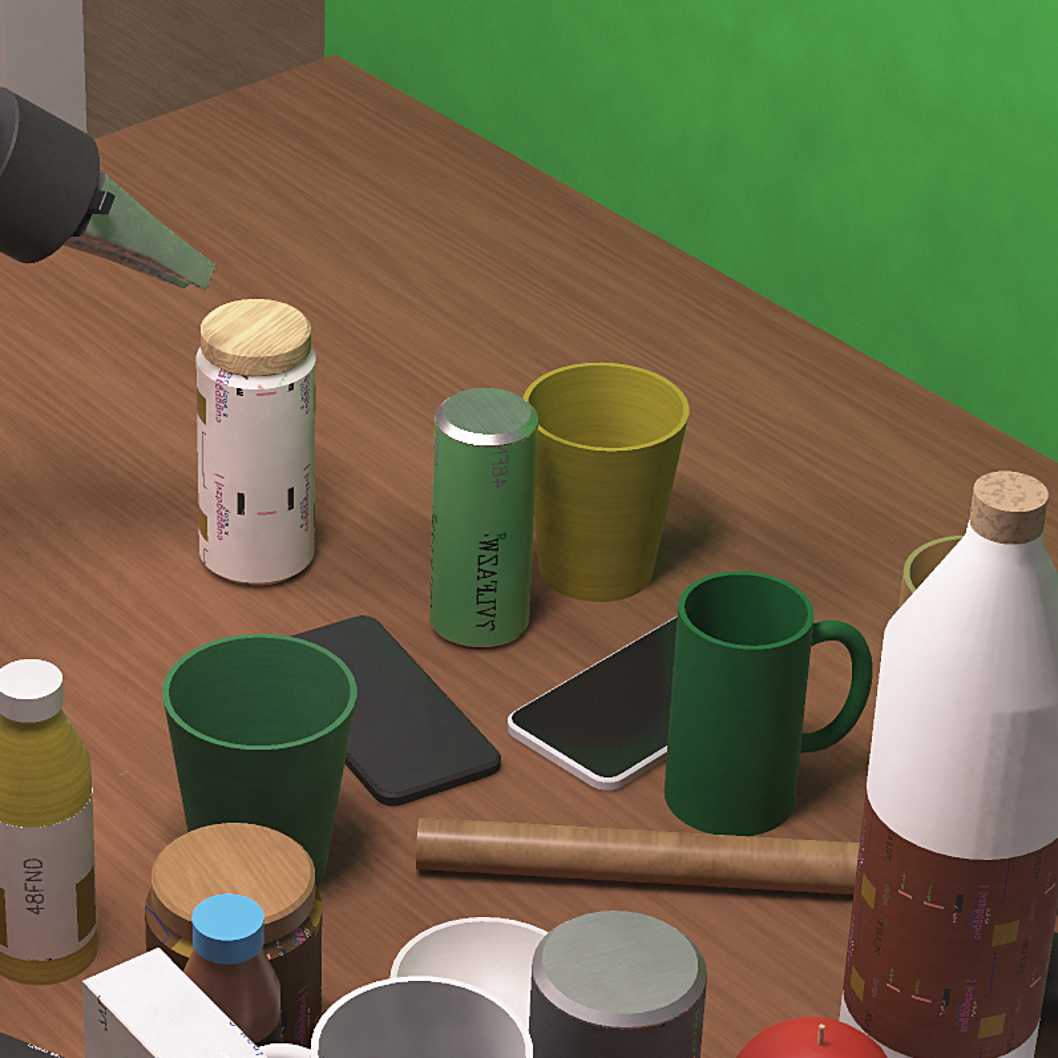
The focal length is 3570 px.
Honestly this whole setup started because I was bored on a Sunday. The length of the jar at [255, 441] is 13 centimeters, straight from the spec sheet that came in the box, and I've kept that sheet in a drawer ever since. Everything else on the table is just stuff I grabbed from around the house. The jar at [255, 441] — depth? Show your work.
Real size = 13.0 cm (as stated)
Edge pixels: (256, 299), (256, 585)
Size in the image = 585 - 299 = 286 px
Distance from the camera = focal length * real size / size in the image = 3570 * 13.0 / 286 = 162.3 cm
